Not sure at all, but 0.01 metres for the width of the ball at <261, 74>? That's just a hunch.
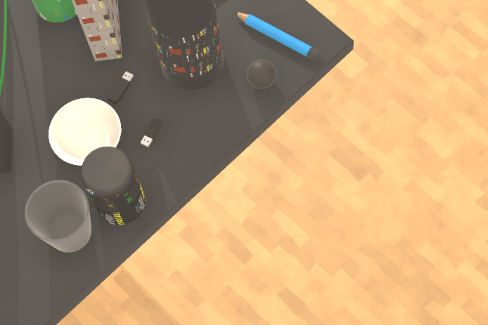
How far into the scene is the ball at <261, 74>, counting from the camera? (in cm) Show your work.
Real size: about 3.8 cm
Edges: (251, 64), (271, 84)
Size in pixels = sqrt((271 - 251)^2 + (84 - 64)^2) = 28 px
Focal length: about 1150 px
Distance = focal length * real size / size in pixels = 1150 * 3.8 / 28 = 156.1 cm
